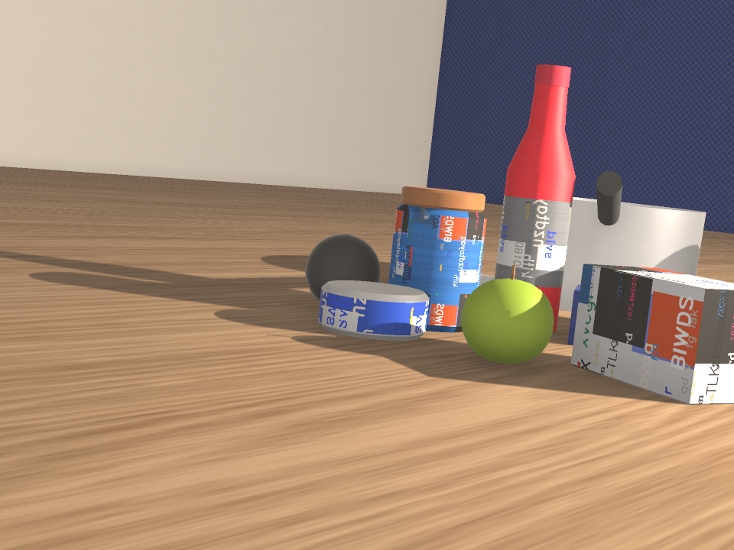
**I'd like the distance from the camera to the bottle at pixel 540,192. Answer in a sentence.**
It's 37.2 in away.

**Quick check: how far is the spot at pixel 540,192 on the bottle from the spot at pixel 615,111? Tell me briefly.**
Around 143.2 in.

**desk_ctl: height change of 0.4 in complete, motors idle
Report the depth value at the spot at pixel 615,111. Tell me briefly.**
174.5 in, roughly.

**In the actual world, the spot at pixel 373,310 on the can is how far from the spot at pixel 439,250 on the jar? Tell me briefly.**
3.8 in or so.

